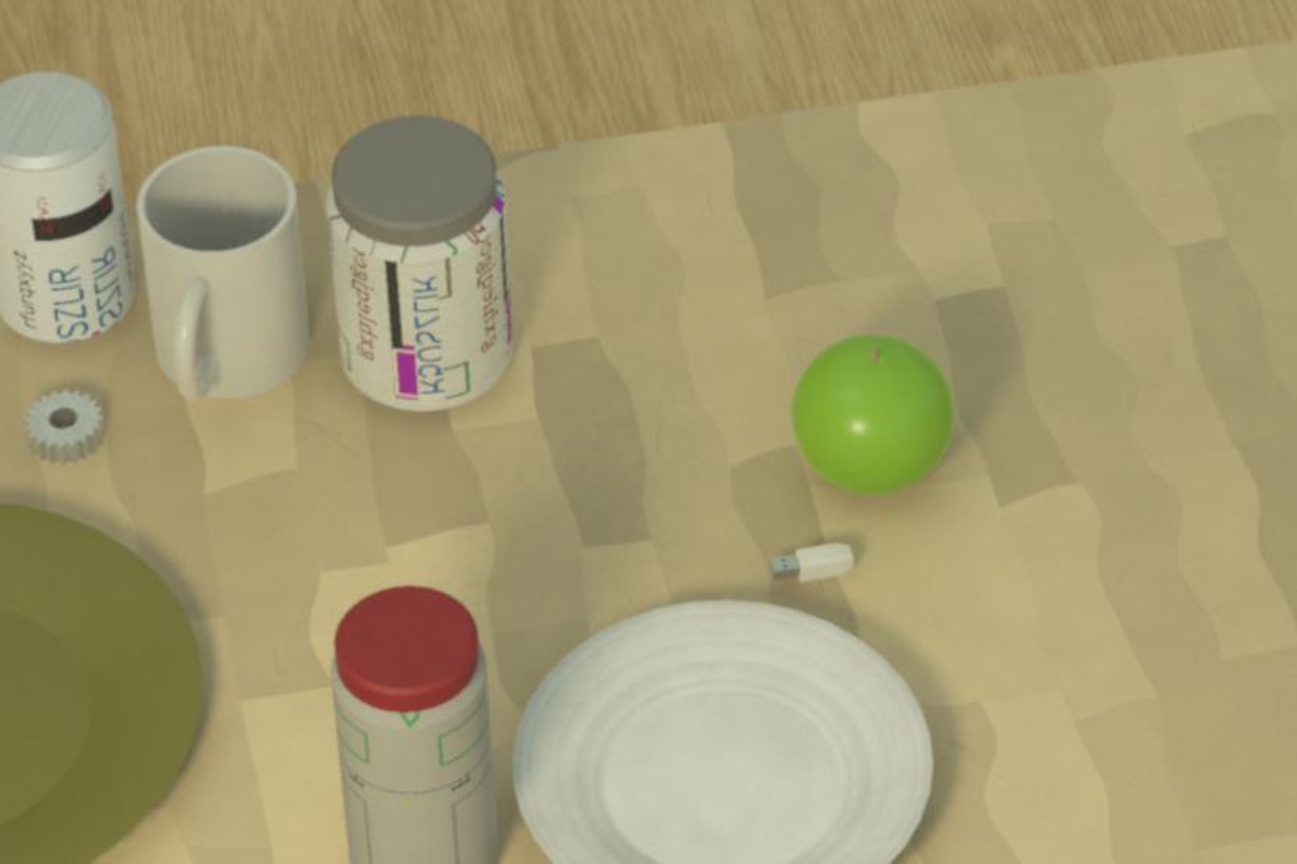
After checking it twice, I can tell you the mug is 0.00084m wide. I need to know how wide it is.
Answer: It looks closer to 0.07m, so I'd double-check that 0.00084m.
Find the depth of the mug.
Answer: 2.13m.
